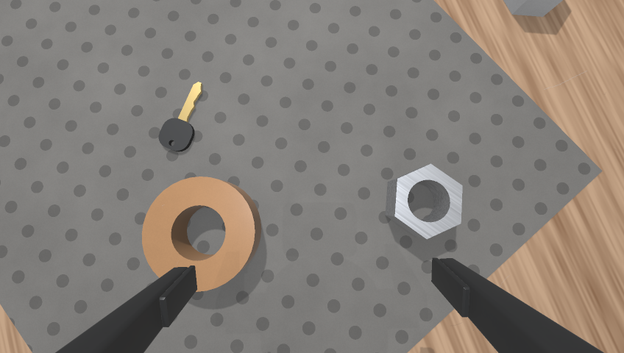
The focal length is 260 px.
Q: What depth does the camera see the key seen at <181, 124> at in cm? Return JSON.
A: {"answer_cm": 17.4}
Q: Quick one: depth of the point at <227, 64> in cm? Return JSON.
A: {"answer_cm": 18.2}
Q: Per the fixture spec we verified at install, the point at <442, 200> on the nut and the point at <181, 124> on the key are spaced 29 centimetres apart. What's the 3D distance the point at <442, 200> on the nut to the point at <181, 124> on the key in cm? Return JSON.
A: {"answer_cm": 29}
